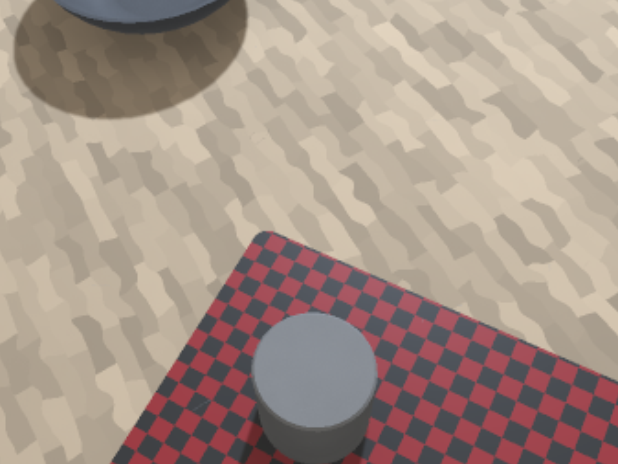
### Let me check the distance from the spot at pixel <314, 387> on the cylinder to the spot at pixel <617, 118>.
My estimate is 26.6 cm.

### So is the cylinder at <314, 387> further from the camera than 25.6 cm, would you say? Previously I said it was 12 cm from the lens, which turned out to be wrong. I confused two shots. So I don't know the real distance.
Yes.

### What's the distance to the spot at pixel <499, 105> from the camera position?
Looks like 47.1 cm.

